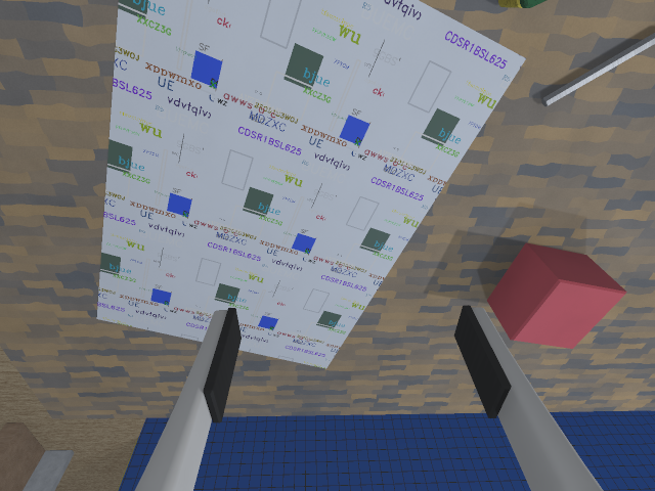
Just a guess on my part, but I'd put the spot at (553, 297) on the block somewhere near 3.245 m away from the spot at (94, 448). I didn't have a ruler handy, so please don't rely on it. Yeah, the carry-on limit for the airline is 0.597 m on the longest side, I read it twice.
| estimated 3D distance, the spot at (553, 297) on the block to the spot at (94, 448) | 2.799 m |
